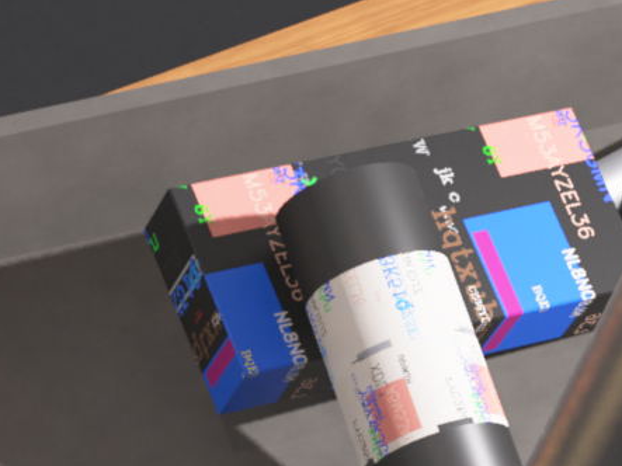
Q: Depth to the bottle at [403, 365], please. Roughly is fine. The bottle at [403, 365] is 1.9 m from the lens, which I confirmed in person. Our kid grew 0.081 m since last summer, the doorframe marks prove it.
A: 1.9 m
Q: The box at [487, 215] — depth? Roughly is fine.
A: Approx. 2 m
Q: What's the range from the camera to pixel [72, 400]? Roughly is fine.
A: Approx. 2 m
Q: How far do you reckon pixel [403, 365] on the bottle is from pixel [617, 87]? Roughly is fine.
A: Approx. 0.3 m
